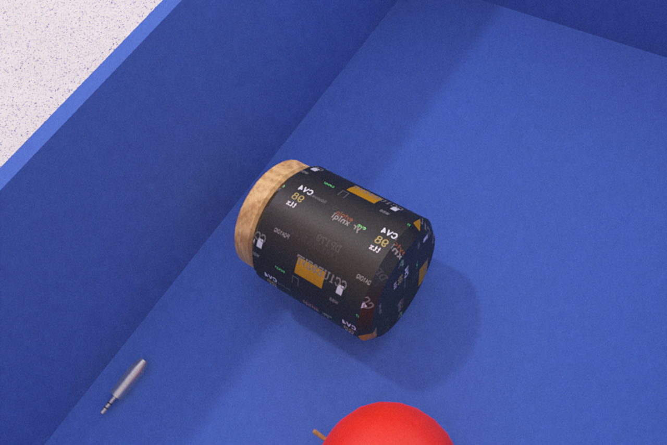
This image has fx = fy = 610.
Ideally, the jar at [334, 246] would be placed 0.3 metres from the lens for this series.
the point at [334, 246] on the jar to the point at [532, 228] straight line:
0.153 metres
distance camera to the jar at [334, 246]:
0.344 metres
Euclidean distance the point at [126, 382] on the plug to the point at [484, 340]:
0.237 metres
